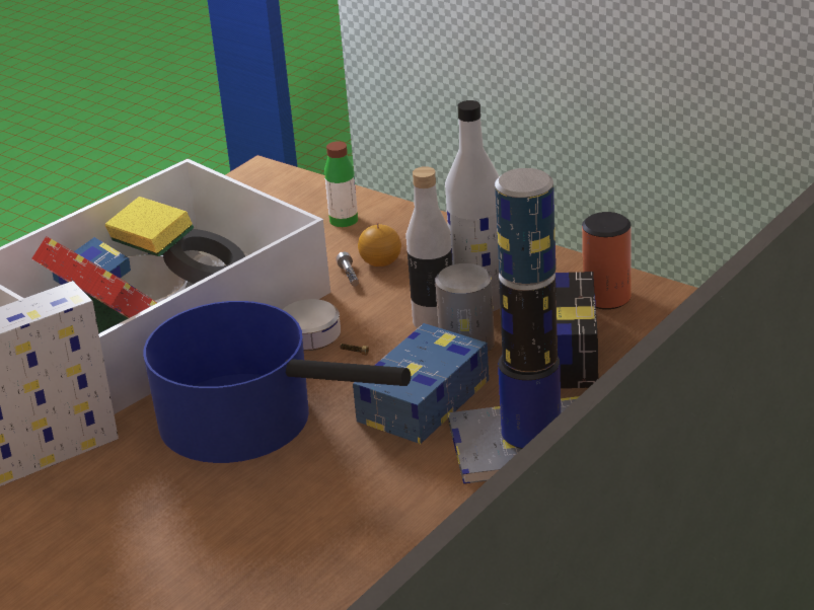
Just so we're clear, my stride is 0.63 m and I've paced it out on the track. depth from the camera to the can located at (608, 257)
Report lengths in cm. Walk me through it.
Actual size ~ 13.4 cm
Edges: (606, 212), (606, 309)
Apparent size = 309 - 212 = 97 px
Focal length ~ 1780 px
Depth = focal length * actual size / apparent size = 1780 * 13.4 / 97 = 245.9 cm
